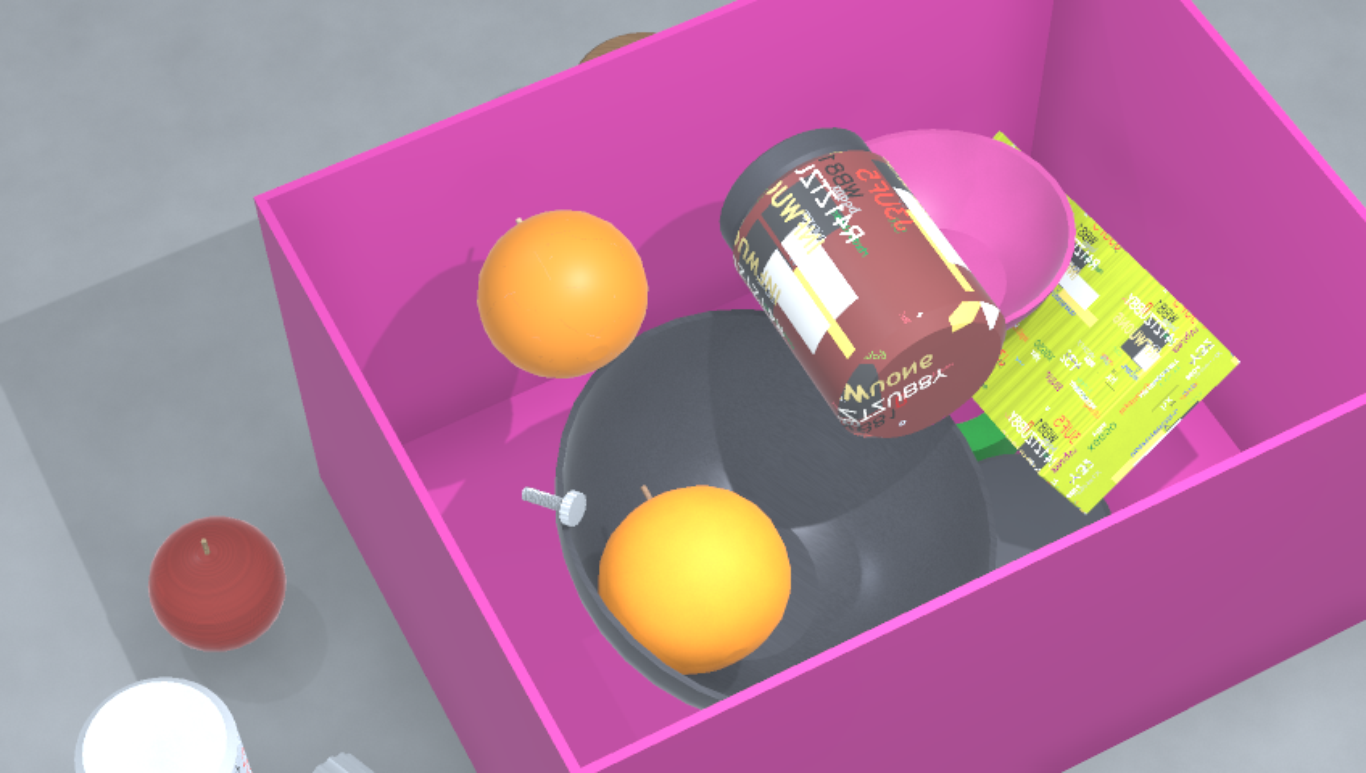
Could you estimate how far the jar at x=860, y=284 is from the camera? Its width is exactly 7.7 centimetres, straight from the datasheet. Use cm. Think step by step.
Physical size ~ 7.7 cm (given)
Endpoints: (784, 338), (934, 225)
Size in pixels = sqrt((934 - 784)**2 + (338 - 225)**2) = 188 px
Focal length ~ 2710 px
Distance from the camera = focal length * physical size / size in pixels = 2710 * 7.7 / 188 = 111.0 cm
